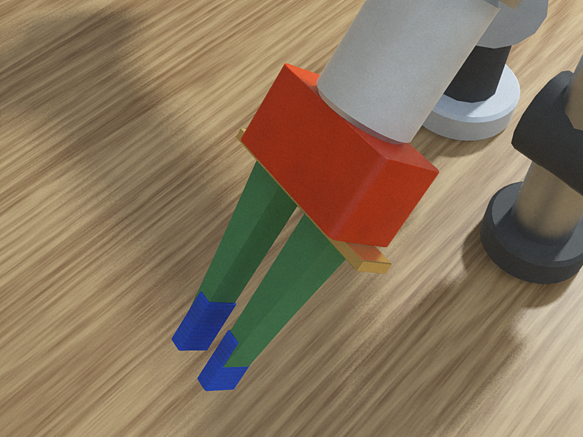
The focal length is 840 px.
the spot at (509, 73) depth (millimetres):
916
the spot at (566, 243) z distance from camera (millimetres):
773
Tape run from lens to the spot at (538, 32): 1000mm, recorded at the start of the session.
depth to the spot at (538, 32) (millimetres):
1000
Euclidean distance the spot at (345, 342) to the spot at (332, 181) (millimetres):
399
